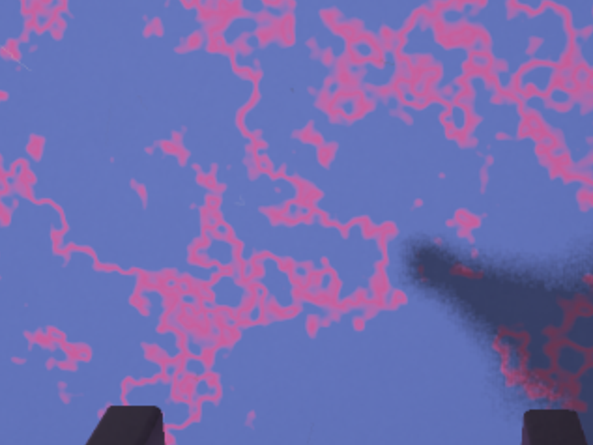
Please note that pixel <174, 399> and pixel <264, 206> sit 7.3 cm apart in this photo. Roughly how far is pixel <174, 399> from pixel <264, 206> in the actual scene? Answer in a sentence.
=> It's 7.3 cm.
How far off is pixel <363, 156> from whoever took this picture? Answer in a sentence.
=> The depth is 23.2 cm.
